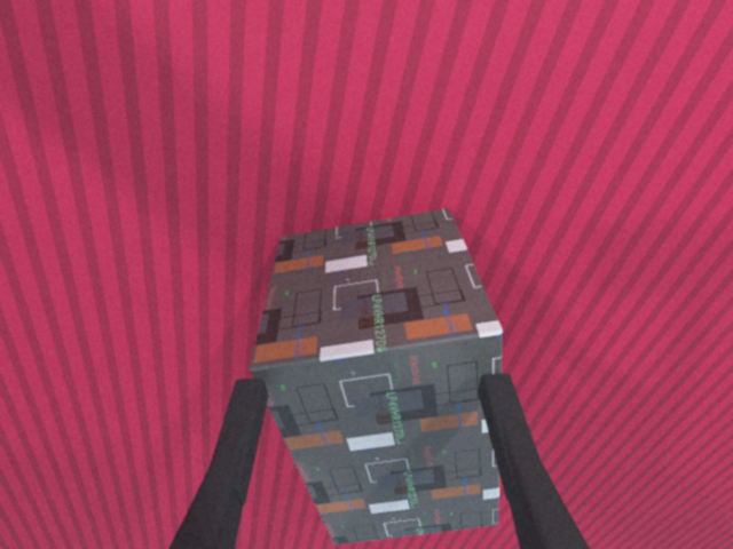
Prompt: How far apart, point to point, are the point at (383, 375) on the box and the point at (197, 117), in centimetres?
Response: 13.4 cm

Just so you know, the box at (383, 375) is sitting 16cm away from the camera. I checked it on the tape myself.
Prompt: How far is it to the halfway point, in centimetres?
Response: 8 cm

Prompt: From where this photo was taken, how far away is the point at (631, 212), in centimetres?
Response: 23.4 cm

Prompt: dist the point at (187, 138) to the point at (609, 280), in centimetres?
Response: 24.8 cm

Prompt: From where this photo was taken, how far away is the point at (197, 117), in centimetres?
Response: 19.6 cm

